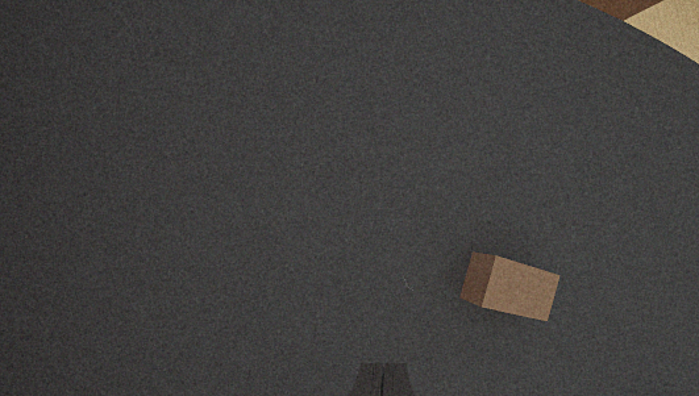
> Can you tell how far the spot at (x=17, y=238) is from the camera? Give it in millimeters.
187
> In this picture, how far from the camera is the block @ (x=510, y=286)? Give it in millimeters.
206
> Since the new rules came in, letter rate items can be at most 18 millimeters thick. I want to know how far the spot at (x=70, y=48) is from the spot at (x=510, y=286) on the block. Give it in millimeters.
340
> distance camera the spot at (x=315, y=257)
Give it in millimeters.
220
